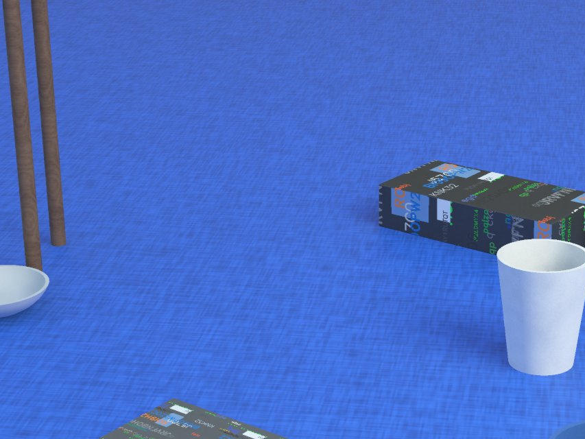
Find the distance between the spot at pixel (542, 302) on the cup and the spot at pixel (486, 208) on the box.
They're about 253mm apart.
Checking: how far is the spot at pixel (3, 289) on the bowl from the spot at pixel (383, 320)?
Roughly 315mm.
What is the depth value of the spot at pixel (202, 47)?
The spot at pixel (202, 47) sits about 2071mm away.
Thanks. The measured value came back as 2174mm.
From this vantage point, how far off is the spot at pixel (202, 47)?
No need to estimate: it's 2174mm.
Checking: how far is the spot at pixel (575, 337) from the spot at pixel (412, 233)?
Straight line: 316mm.
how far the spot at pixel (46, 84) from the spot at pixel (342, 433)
486mm
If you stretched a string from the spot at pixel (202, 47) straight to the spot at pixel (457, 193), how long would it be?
827mm
